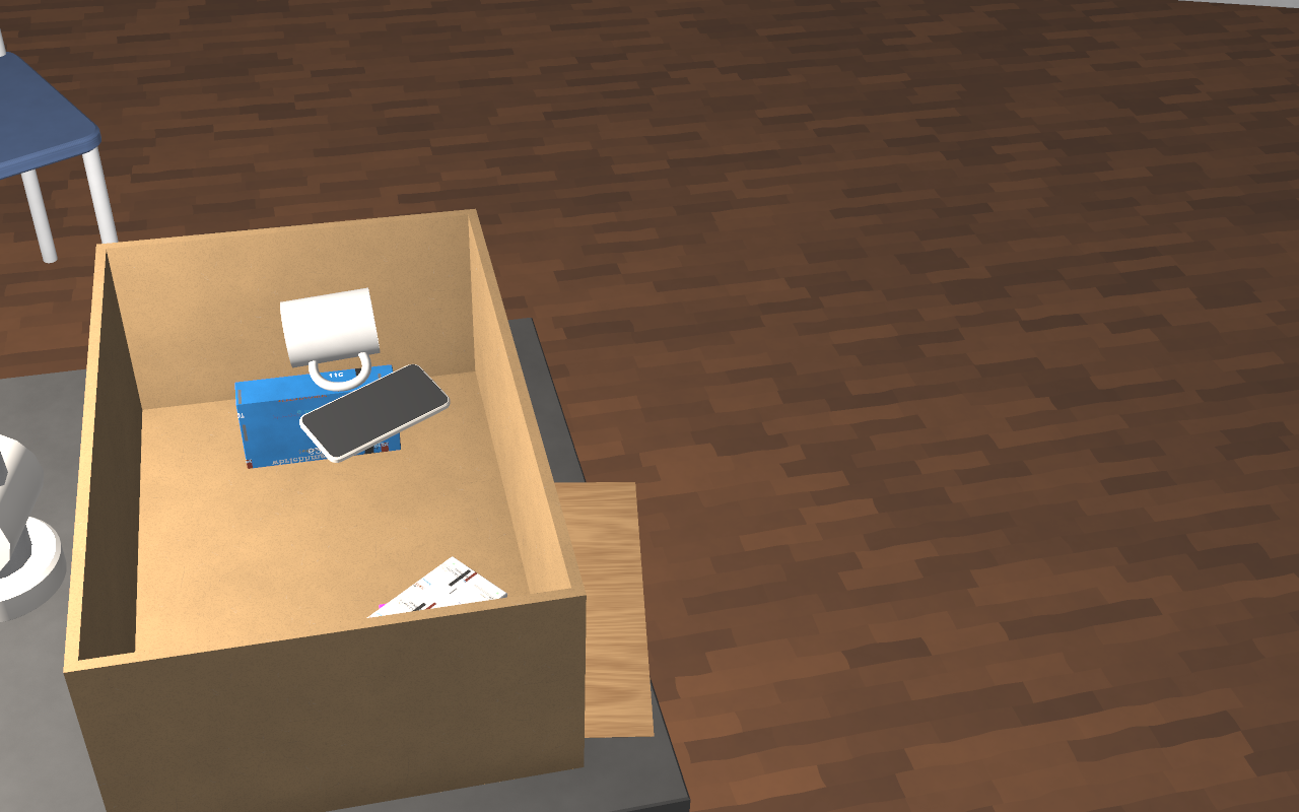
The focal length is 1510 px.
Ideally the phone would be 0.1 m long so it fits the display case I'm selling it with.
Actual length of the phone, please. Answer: 0.15 m end to end.
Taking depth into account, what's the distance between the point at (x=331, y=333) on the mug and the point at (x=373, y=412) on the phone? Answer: My estimate is 0.1 m.
